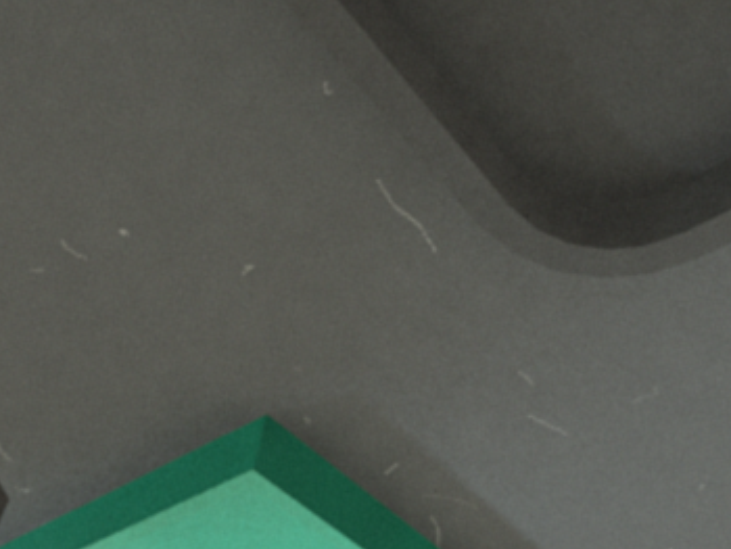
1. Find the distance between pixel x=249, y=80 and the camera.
6.3 inches
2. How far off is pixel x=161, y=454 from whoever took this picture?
9.2 inches
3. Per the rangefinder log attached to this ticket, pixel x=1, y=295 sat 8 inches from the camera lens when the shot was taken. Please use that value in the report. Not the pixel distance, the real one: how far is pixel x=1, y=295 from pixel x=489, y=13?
4.9 inches
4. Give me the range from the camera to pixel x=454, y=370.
8 inches
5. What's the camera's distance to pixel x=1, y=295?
8 inches
